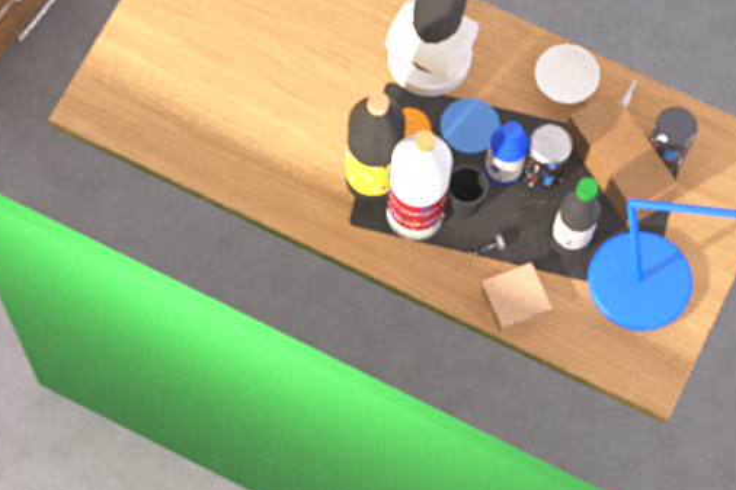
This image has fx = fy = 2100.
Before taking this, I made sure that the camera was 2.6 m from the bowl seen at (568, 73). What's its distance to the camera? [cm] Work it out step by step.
Depth = 260.0 cm (as stated)
So the depth is 260.0 cm.
